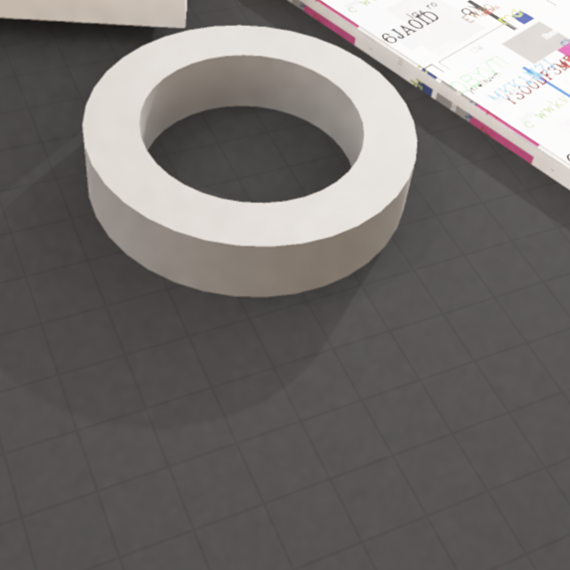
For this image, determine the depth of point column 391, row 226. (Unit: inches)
12.7
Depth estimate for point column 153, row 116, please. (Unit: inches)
13.5
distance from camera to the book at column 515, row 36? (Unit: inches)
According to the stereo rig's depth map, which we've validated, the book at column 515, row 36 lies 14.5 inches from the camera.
14.5
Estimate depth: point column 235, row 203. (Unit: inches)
11
